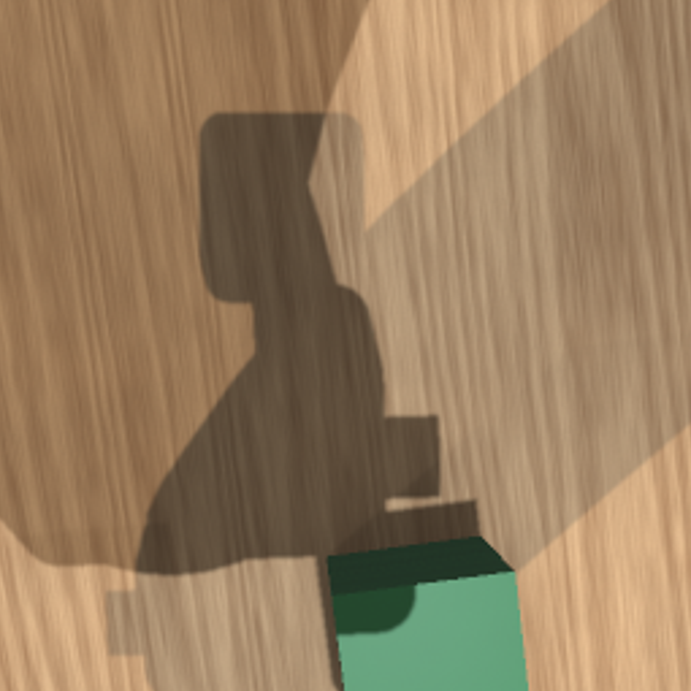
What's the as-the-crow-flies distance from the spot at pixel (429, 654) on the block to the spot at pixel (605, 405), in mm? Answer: 96 mm.
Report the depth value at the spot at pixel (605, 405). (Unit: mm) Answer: 298 mm.
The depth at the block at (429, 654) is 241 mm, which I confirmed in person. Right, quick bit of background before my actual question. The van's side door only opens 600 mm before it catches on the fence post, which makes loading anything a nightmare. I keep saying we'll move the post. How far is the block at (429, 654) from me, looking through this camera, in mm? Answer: 241 mm.
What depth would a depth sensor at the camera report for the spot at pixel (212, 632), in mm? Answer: 283 mm.
